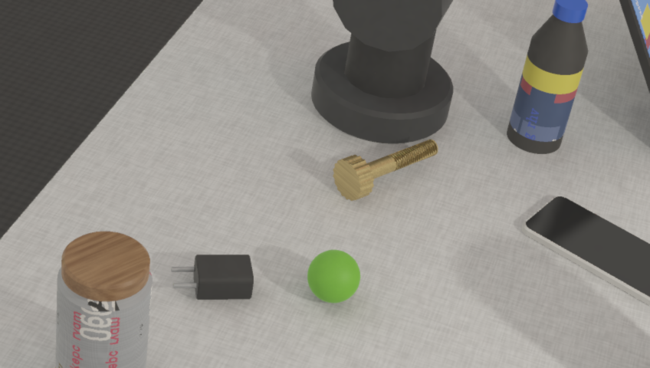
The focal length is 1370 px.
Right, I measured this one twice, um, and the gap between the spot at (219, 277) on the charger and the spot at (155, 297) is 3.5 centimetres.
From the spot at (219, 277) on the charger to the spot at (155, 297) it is 3.5 centimetres.
